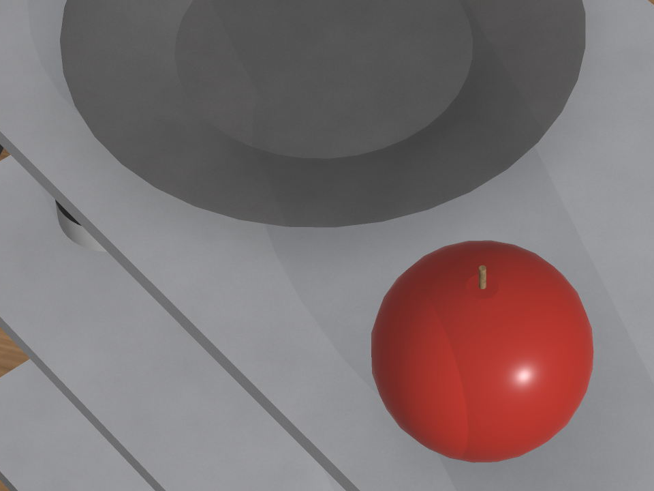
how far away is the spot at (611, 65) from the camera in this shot It's 1.28 m away.
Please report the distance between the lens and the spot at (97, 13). The spot at (97, 13) sits about 1.29 m away.
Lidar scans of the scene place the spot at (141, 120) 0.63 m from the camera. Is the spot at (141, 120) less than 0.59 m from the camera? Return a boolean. false
